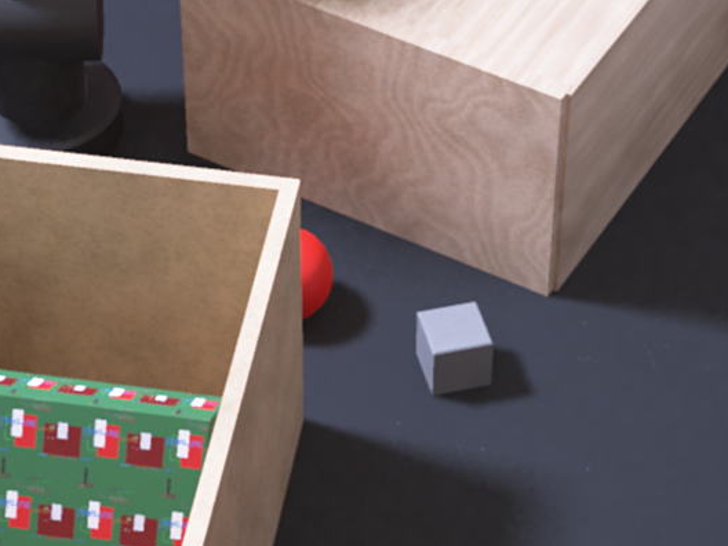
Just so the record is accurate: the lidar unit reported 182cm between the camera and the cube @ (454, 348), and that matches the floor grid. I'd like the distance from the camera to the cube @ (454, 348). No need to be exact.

182cm

